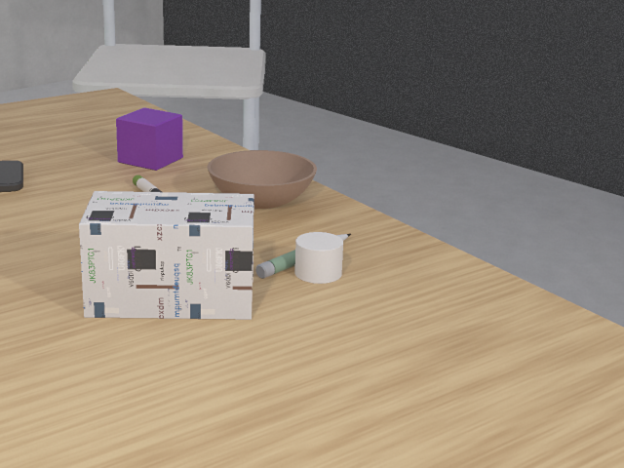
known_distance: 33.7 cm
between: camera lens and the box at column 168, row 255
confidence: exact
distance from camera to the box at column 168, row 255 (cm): 33.7
